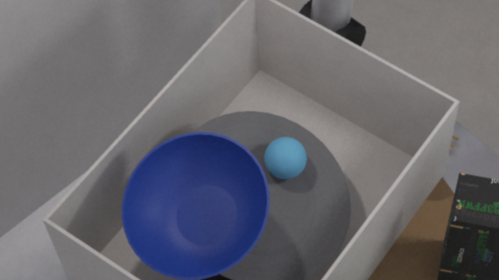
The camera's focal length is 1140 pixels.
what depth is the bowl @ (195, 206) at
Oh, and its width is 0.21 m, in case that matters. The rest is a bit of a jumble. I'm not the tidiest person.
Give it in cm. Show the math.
Real span = 21.0 cm (given)
Edges: (122, 206), (269, 206)
Apparent span = 269 - 122 = 147 px
Distance from the camera = focal length * real span / apparent span = 1140 * 21.0 / 147 = 162.9 cm
